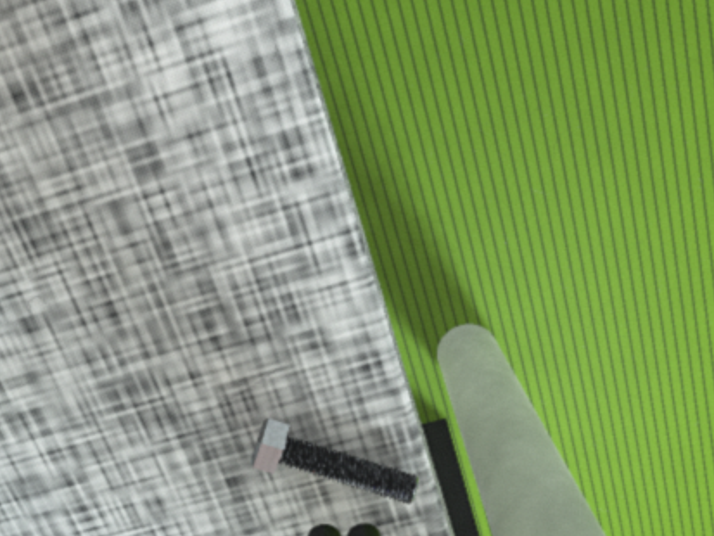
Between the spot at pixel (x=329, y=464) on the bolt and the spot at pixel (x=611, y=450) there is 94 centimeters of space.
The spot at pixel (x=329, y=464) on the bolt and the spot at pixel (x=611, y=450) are 94 centimeters apart.
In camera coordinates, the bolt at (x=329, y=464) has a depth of 20 centimeters.
